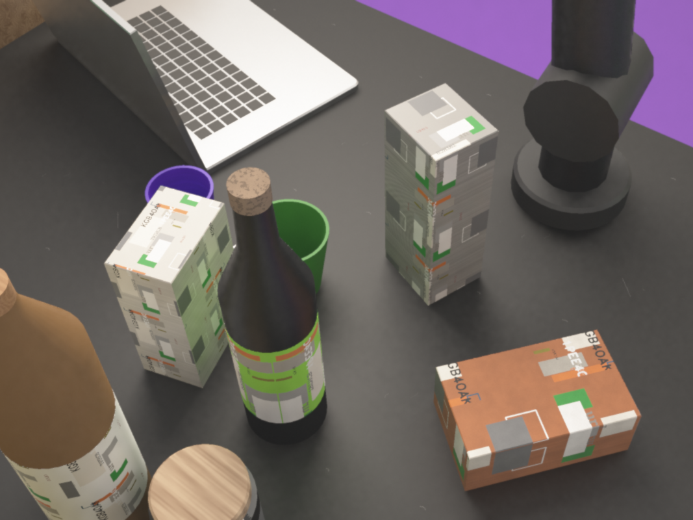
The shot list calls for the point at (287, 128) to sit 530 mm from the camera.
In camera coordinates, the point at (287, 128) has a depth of 1095 mm.
